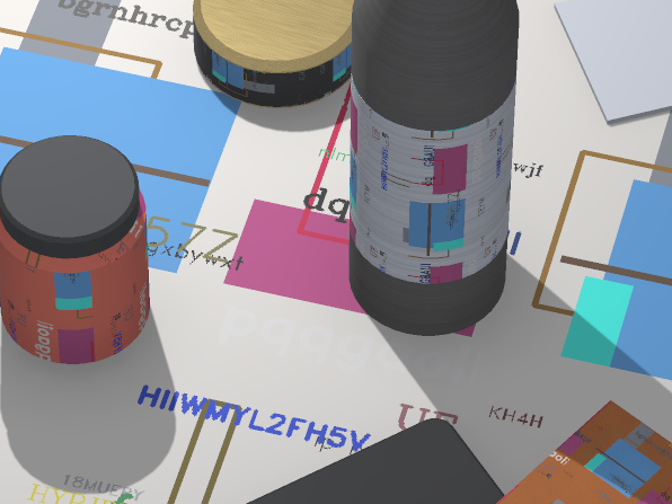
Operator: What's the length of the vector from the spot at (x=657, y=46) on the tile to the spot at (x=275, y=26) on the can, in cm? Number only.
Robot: 20
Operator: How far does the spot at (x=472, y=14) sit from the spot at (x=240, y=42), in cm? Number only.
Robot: 25
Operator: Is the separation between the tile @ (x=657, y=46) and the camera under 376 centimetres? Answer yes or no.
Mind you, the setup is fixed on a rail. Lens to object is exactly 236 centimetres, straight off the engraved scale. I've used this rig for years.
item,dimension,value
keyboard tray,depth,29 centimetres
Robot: yes
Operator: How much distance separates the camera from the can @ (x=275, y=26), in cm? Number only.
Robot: 232
